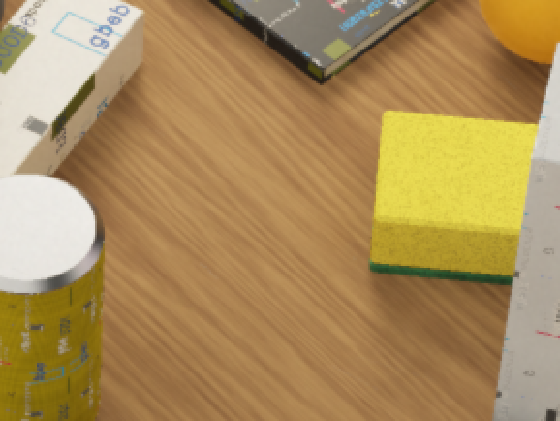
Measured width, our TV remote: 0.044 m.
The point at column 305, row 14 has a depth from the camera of 1.98 m.
